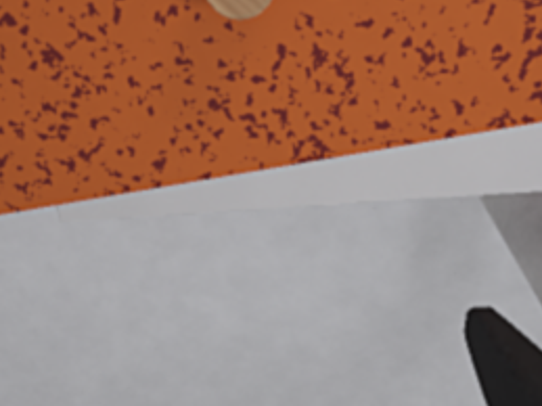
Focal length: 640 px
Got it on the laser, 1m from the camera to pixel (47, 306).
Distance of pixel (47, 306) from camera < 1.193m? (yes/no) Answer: yes
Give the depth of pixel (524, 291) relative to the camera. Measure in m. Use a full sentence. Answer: The depth of pixel (524, 291) is 0.981m.
